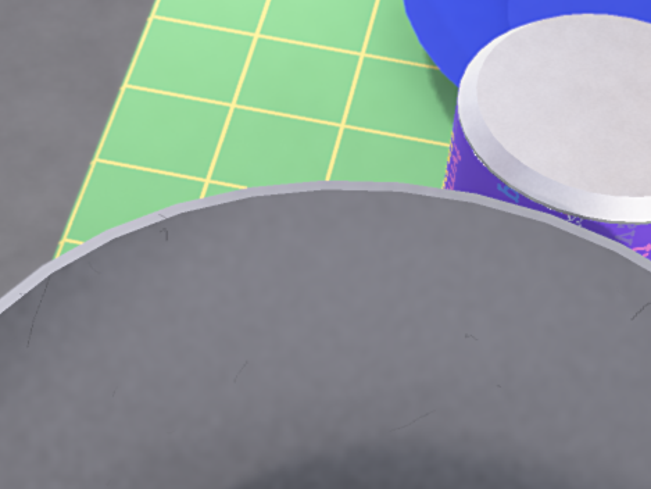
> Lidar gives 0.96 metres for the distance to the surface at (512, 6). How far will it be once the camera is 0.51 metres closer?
0.45 metres
